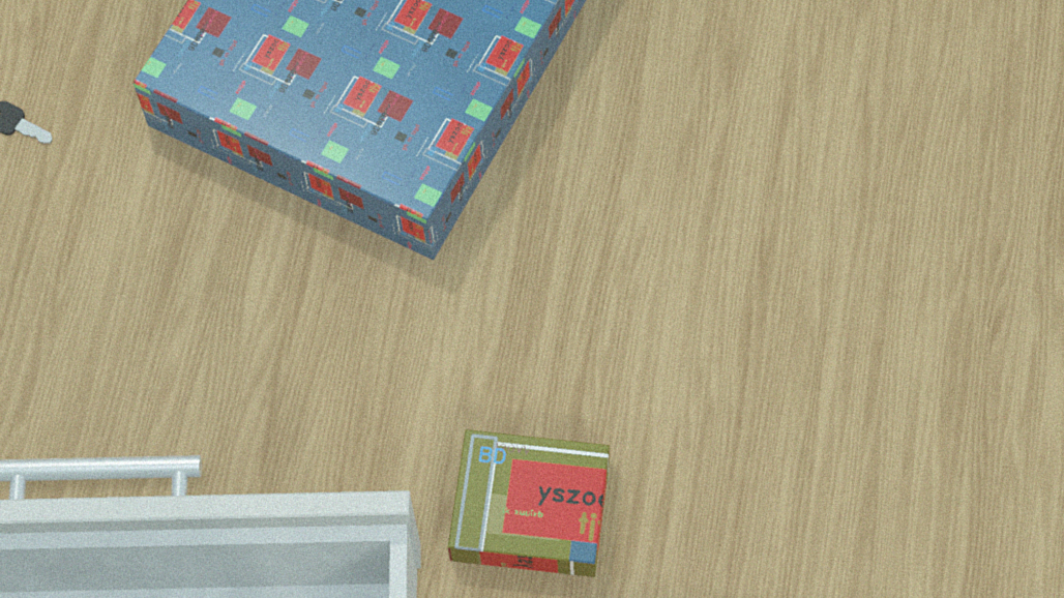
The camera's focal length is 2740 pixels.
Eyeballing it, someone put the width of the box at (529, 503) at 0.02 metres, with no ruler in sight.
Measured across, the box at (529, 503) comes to 0.08 metres.
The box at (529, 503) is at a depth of 1.49 metres.
